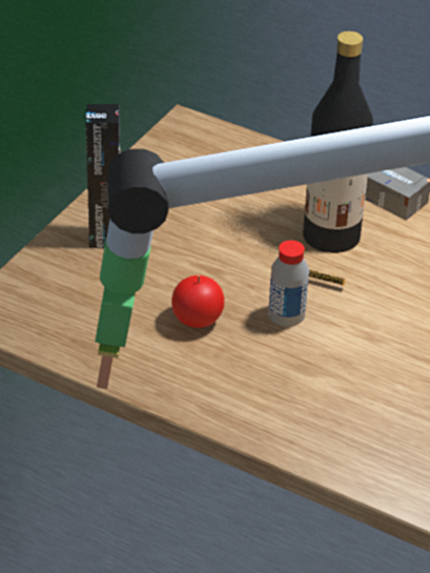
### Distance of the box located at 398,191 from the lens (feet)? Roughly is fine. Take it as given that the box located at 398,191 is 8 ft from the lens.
It's 8 ft away.

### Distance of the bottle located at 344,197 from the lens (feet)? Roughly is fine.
Depth: 8 ft.

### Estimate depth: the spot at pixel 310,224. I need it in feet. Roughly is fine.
8 ft.

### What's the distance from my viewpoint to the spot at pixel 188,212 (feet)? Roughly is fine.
It's 8 ft away.

